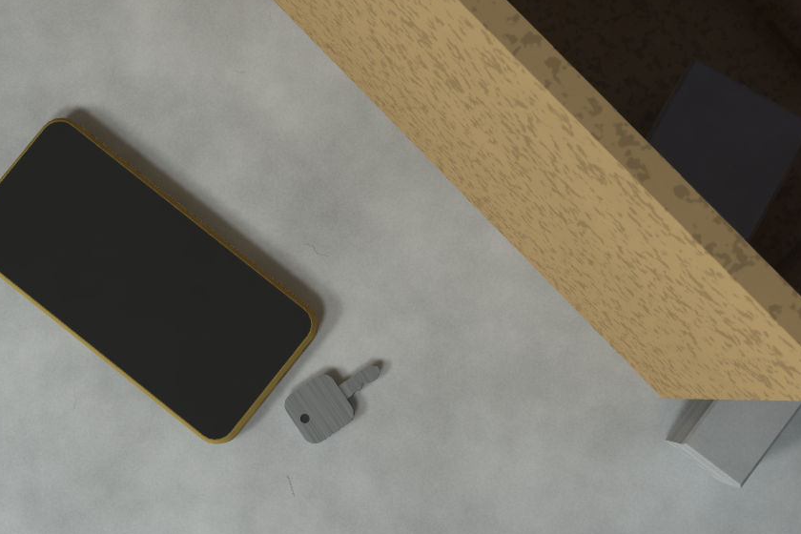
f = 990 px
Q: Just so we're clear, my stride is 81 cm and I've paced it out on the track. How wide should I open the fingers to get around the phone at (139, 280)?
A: 7.1 cm
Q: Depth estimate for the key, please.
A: 41.9 cm
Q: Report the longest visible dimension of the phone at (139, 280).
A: 14.8 cm
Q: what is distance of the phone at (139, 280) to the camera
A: 41.8 cm
